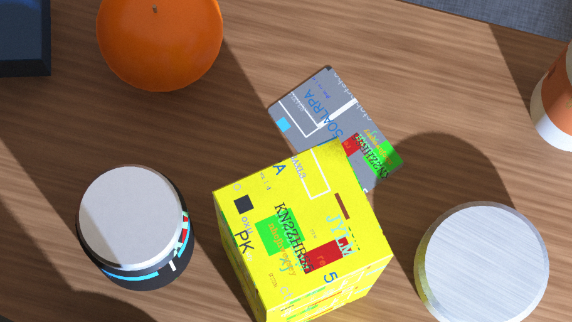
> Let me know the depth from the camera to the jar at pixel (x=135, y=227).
The camera depth at the jar at pixel (x=135, y=227) is 32.9 in.
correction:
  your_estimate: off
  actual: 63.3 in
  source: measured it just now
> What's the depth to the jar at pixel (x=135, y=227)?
The depth of the jar at pixel (x=135, y=227) is 63.3 in.
